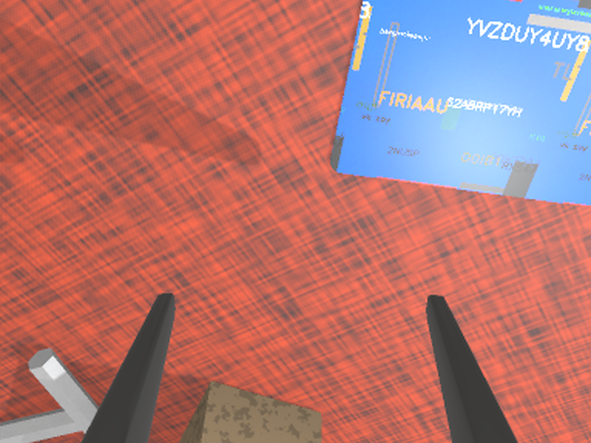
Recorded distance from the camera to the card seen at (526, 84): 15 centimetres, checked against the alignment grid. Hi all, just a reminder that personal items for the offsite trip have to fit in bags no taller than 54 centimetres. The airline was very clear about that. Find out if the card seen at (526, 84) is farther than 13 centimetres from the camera Yes
